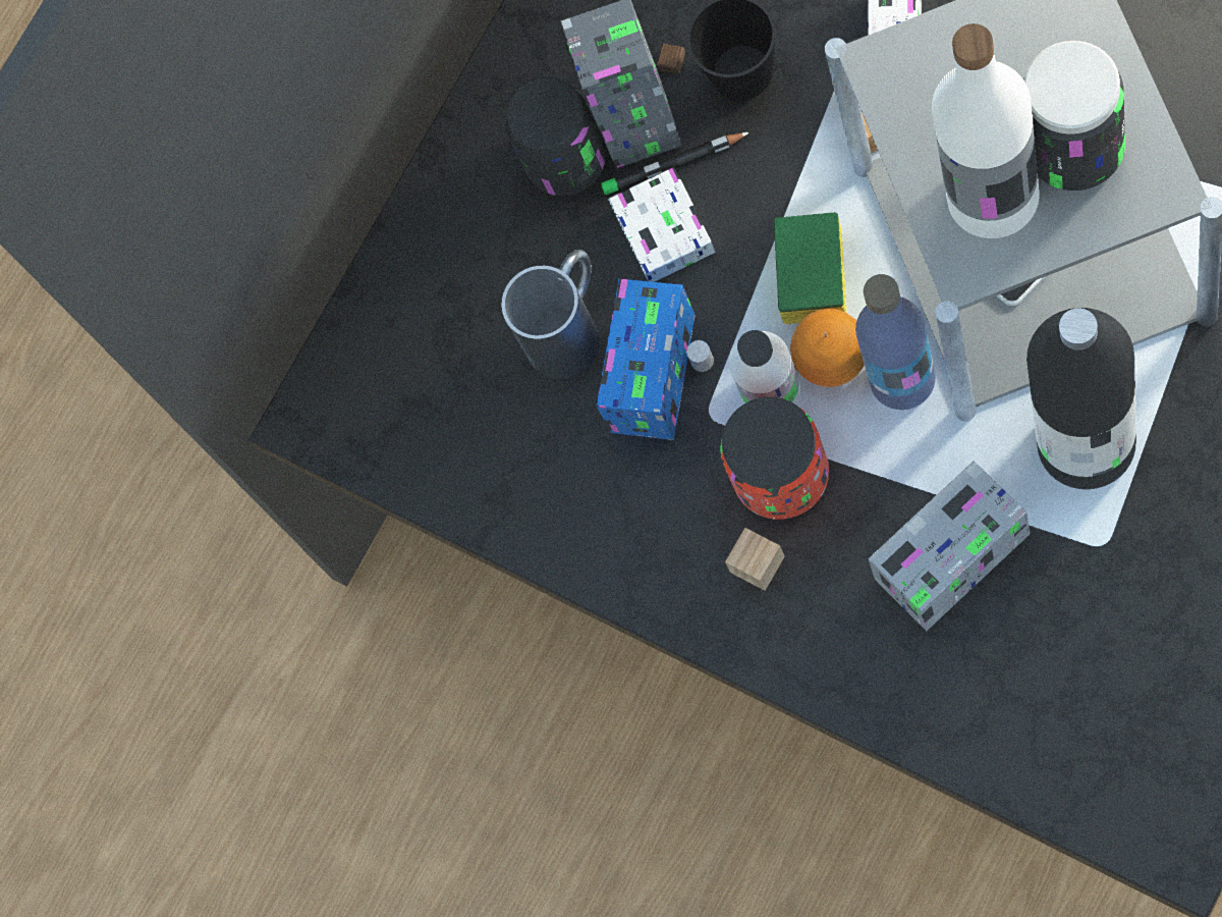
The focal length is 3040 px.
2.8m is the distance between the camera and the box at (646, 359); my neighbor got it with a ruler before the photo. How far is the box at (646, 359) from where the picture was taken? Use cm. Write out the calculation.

Depth = 280.0 cm (as stated)
There's nothing to calculate: the depth is 280.0 cm.
